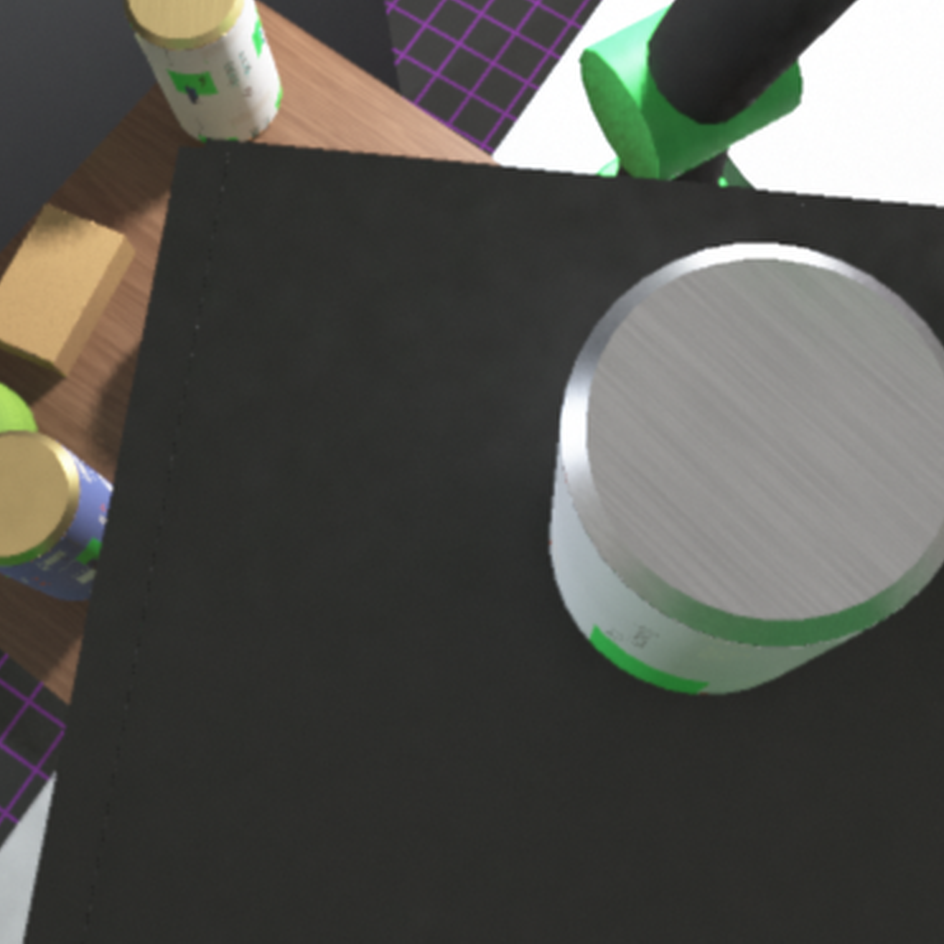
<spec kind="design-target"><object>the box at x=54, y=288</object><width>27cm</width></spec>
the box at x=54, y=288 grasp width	6cm
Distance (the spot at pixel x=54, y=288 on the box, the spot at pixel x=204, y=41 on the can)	17cm
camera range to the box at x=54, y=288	80cm
